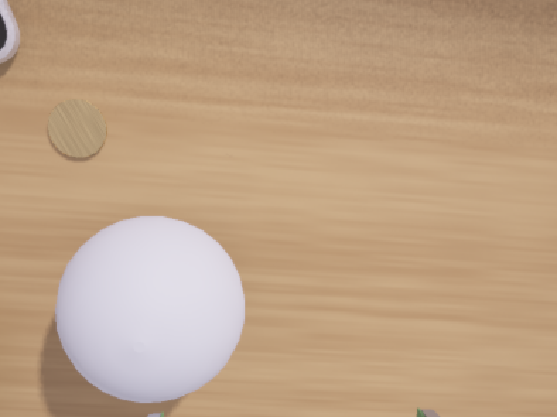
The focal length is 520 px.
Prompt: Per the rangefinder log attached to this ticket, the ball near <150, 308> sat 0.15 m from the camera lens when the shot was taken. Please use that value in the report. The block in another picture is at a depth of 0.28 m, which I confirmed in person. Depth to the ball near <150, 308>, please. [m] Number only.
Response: 0.15

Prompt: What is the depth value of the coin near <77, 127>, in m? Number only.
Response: 0.198

